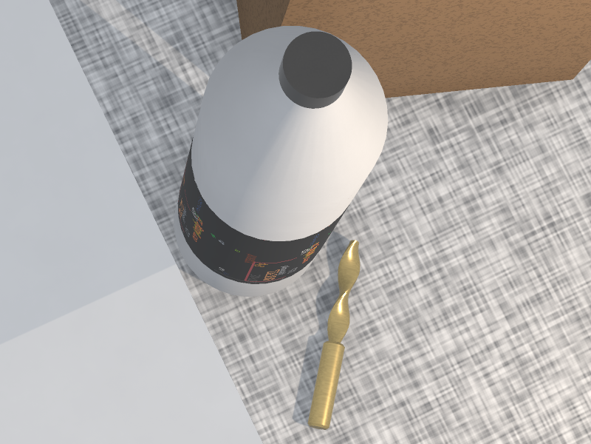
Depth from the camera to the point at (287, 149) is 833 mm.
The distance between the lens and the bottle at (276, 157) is 838 mm.
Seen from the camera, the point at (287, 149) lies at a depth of 833 mm.
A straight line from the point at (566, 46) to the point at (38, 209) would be 892 mm long.
